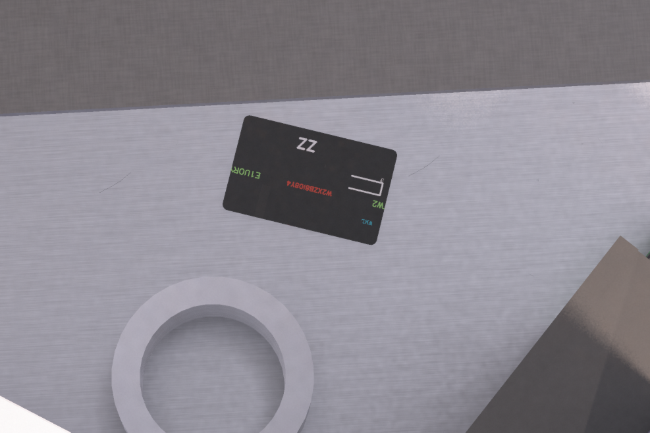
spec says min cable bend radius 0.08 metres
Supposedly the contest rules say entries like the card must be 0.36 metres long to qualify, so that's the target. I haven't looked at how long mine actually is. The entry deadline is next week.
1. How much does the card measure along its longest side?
0.09 metres
